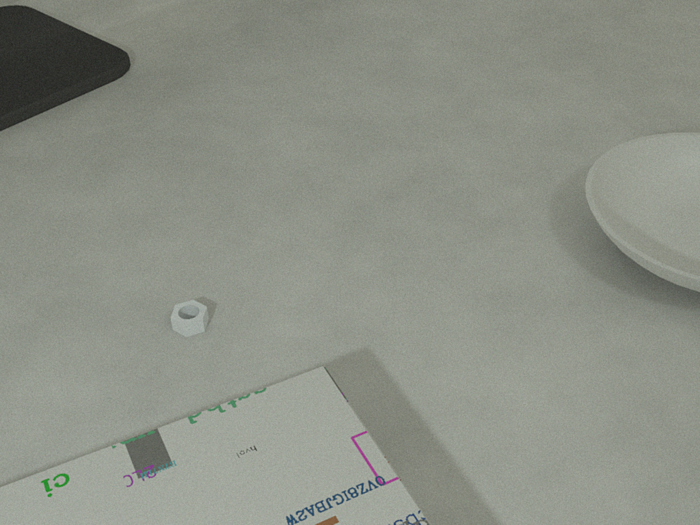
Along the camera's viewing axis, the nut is 431 mm out.
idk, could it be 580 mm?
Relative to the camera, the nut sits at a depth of 431 mm.
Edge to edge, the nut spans 18 mm.
